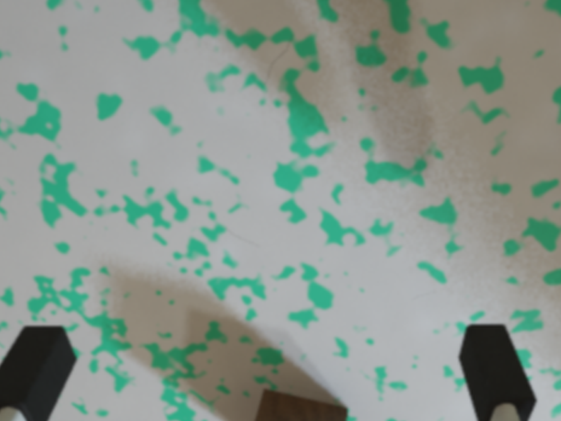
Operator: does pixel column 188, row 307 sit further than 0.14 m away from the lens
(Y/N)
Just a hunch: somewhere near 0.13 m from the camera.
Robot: Y
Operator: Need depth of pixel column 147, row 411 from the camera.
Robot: about 0.2 m
